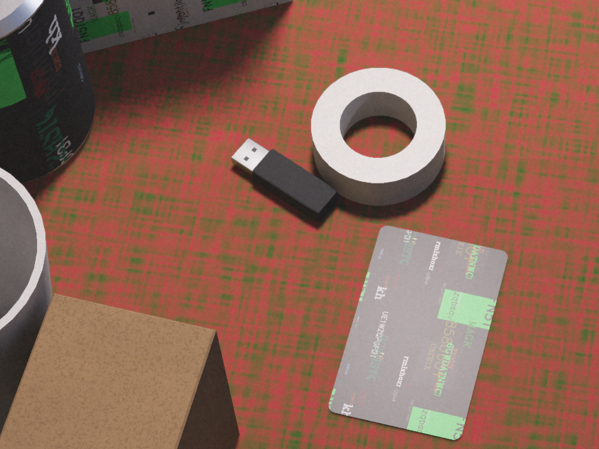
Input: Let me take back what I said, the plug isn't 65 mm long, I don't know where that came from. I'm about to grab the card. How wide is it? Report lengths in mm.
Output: 54 mm
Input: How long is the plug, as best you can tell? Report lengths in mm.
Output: 48 mm
